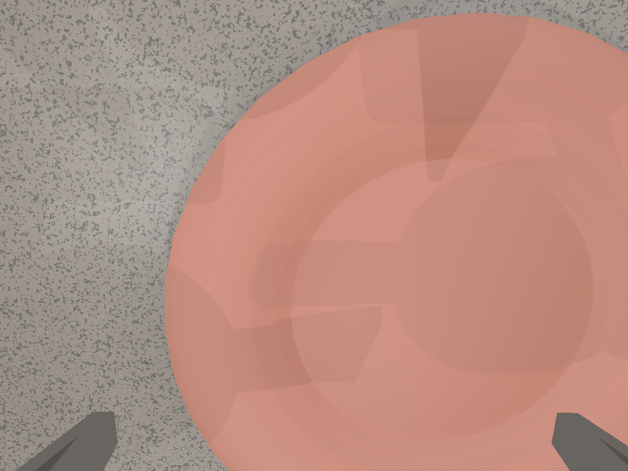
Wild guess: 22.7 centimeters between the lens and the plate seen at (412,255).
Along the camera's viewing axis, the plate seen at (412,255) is 16 centimeters out.
